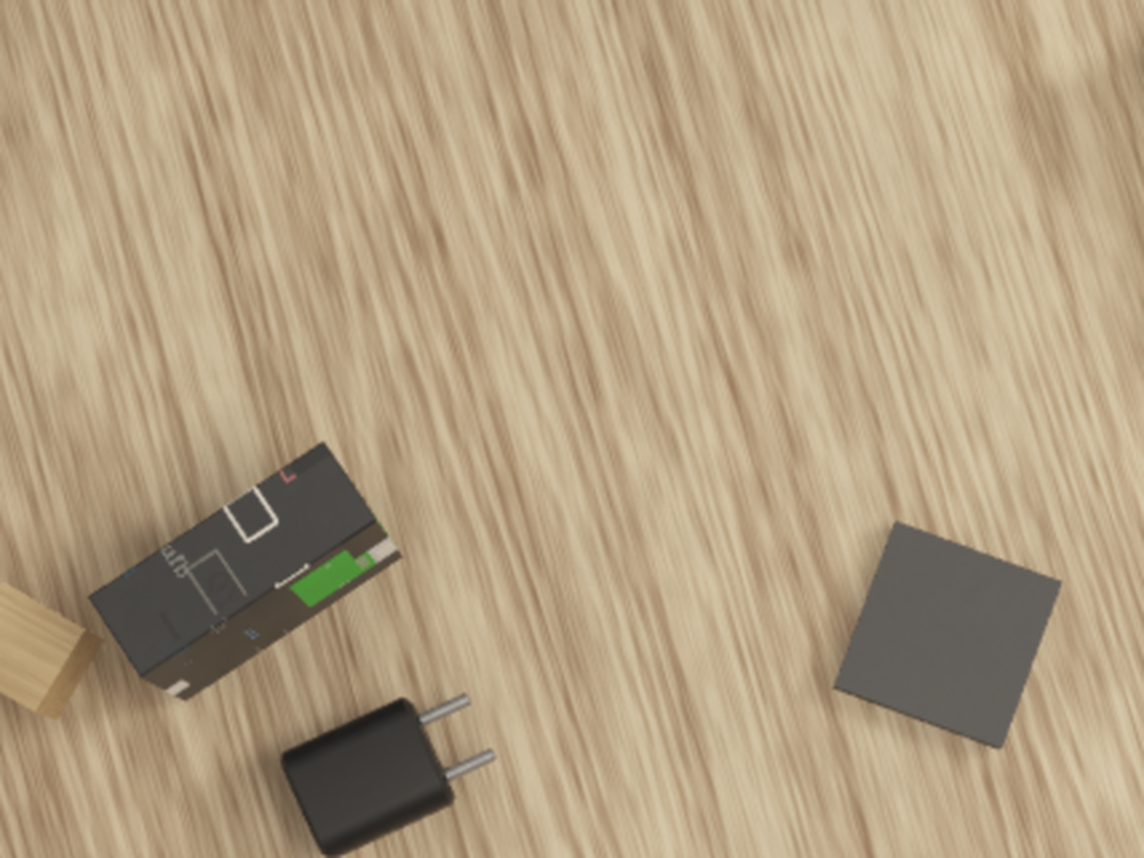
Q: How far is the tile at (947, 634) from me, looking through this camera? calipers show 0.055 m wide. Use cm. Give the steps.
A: Actual size = 5.5 cm (from the question)
Endpoints: (863, 604), (1029, 665)
Size in the image = √((1029 - 863)² + (665 - 604)²) = 177 px
Focal length ≈ 2860 px
Distance = focal length × actual size / size in the image = 2860 × 5.5 / 177 = 88.9 cm
